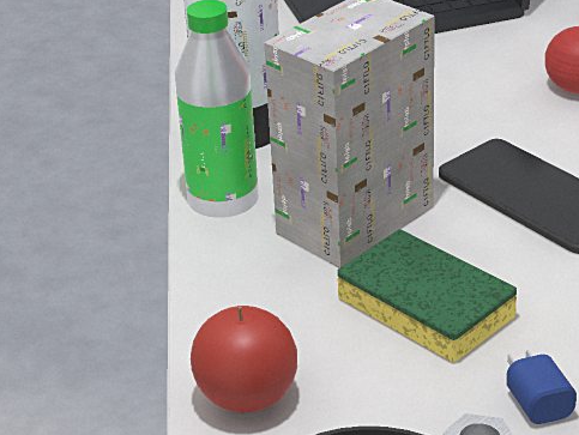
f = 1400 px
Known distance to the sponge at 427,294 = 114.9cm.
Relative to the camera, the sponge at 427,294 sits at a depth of 114.9cm.
